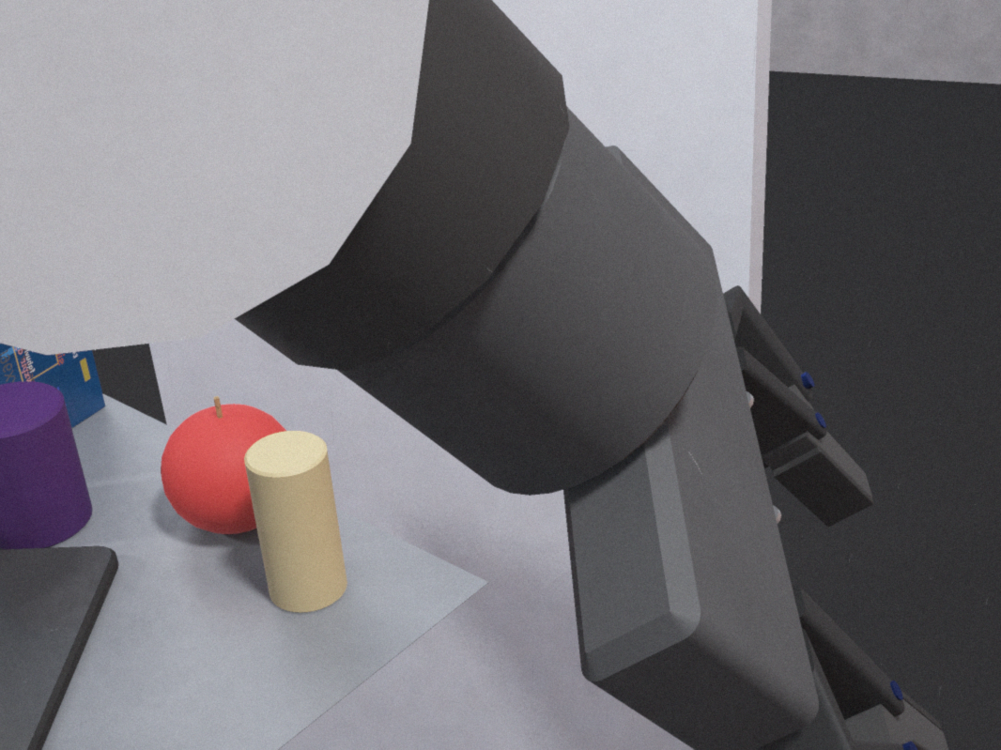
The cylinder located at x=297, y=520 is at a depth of 574 millimeters.
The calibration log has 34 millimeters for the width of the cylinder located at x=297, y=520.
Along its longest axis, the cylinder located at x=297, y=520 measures 82 millimeters.
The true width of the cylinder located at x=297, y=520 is 34 millimeters.
